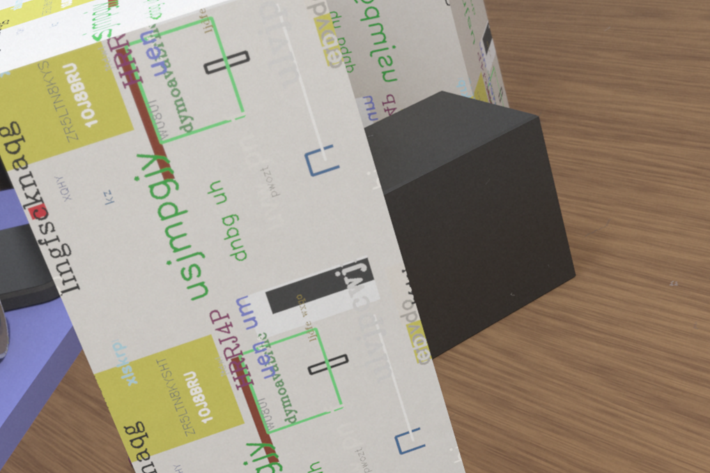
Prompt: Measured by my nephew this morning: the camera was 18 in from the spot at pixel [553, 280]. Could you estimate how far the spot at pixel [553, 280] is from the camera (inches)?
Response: 18 in.

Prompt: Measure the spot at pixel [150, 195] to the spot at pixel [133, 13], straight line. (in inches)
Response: 1.2 in.

